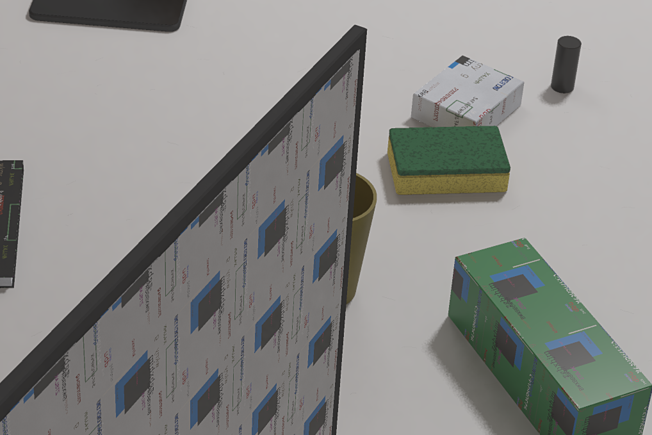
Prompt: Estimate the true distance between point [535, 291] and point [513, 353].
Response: approx. 2.3 inches

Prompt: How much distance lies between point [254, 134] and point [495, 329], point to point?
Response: approx. 23.3 inches

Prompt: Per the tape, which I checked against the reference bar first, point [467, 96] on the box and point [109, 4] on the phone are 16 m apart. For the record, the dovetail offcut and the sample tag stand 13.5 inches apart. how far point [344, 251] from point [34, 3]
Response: approx. 35 inches

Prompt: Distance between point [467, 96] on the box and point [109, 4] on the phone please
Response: It looks closer to 15.9 inches, so I'd double-check that 16 m.

